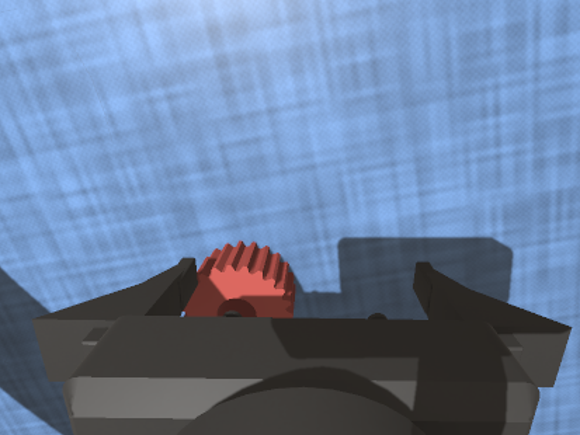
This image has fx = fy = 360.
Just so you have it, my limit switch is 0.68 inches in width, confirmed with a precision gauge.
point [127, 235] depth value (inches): 6
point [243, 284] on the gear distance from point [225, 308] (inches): 1
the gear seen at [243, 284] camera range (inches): 5
